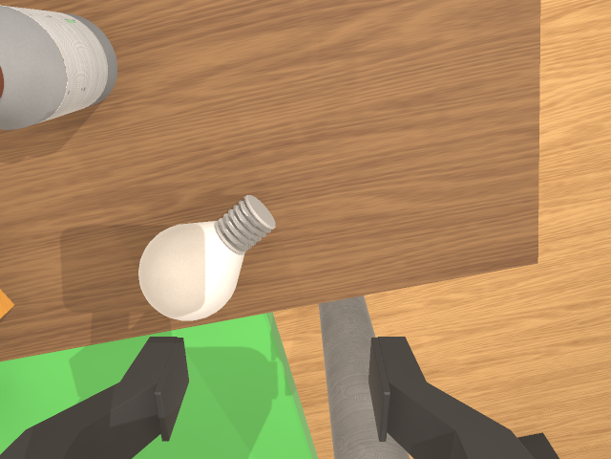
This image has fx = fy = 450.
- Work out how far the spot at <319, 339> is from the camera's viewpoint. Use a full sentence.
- The camera is separated from the spot at <319, 339> by 128.5 cm.
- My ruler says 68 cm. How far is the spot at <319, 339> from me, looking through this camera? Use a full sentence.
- Seen from the camera, the spot at <319, 339> lies at a depth of 68 cm.
